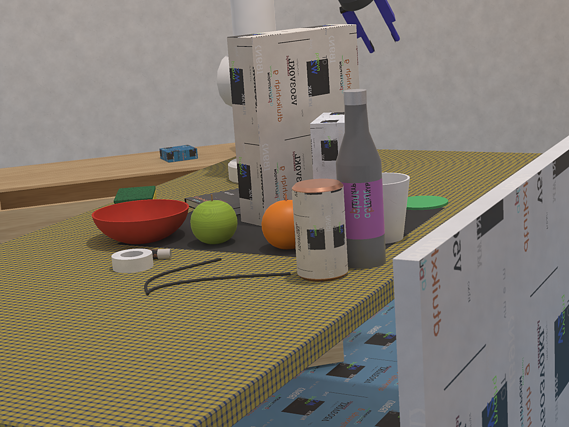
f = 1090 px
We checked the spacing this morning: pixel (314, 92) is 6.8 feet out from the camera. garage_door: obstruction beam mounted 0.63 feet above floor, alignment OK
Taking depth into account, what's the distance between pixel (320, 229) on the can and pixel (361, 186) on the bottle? 0.3 feet
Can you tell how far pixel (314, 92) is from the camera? 6.8 feet
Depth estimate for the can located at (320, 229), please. 5.4 feet
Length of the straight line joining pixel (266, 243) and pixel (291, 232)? 0.3 feet
